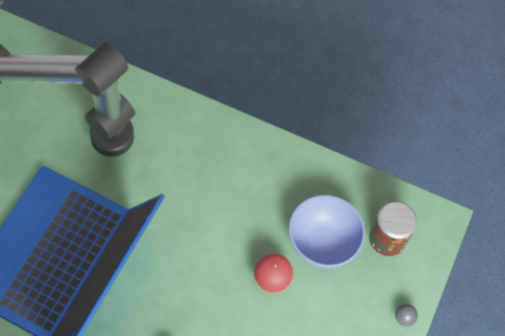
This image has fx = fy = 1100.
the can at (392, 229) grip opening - 0.07 m
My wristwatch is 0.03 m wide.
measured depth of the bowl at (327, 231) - 2.15 m
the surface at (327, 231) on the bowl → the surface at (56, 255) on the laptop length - 0.53 m
